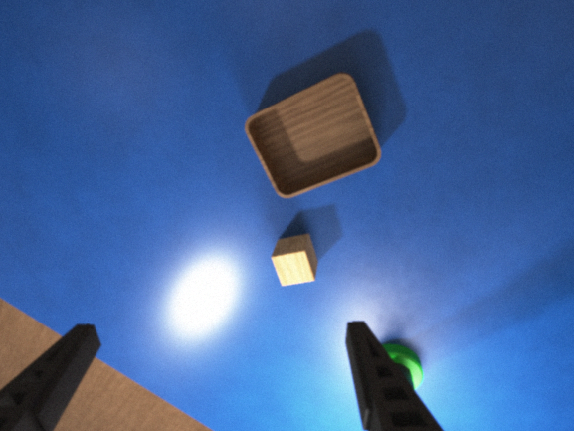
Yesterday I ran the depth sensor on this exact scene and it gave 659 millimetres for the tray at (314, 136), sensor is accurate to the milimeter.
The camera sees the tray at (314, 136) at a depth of 659 millimetres.
